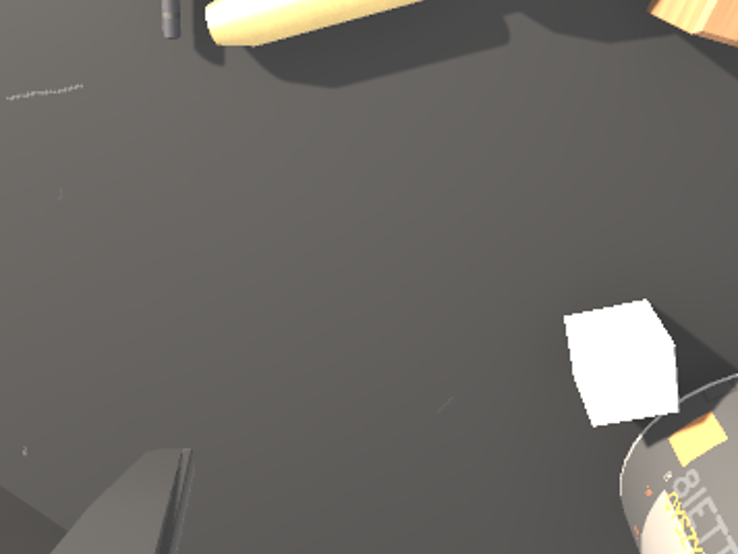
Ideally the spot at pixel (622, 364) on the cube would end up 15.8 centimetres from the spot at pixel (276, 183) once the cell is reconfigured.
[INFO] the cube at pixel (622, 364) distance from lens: 15.8 centimetres
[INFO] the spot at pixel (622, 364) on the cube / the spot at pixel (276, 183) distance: 8.8 centimetres
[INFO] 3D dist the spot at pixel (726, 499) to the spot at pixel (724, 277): 5.1 centimetres
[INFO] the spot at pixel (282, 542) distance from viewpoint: 21.9 centimetres
